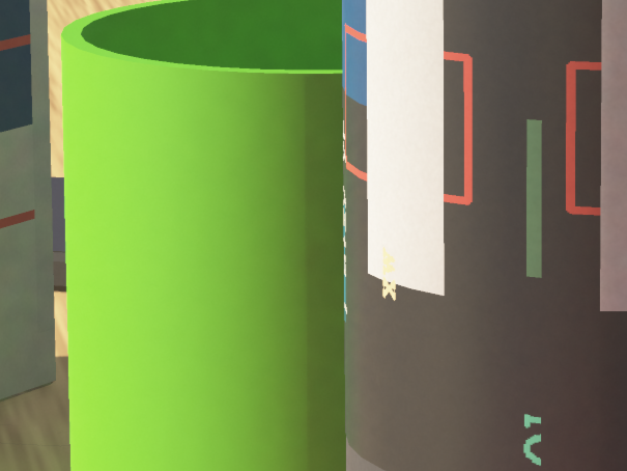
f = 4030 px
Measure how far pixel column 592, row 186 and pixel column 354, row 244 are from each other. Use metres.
0.042 m
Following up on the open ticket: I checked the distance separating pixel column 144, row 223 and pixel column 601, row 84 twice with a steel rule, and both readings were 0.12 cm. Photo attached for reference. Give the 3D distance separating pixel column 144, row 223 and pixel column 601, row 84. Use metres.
About 0.115 m, going by the photo. Is 0.12 cm a typo?
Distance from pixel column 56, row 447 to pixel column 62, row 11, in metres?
0.494 m
